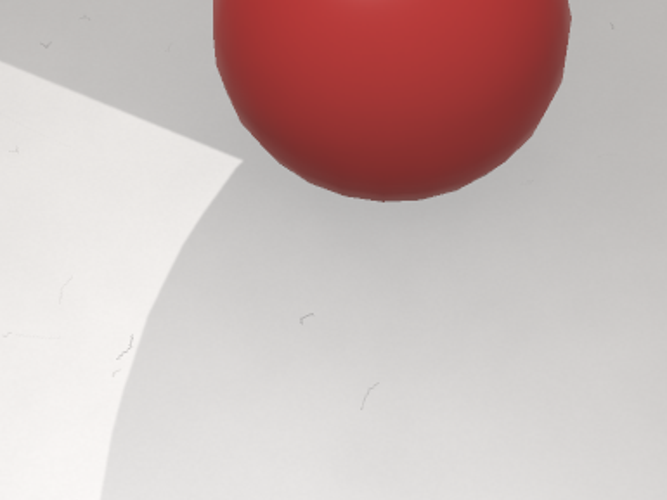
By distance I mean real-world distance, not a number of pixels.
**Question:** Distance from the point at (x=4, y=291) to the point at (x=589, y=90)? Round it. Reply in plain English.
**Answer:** Roughly 12 centimeters.

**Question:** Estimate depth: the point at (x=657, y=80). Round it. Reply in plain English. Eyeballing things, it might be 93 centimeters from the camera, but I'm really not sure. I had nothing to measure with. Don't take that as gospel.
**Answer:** 54 centimeters, roughly.

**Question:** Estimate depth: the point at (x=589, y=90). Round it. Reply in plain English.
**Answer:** Depth: 53 centimeters.

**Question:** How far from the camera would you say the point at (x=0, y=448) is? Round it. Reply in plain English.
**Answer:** About 48 centimeters from the camera.

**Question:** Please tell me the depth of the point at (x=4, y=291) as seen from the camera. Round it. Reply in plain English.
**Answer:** I'd estimate 50 centimeters.

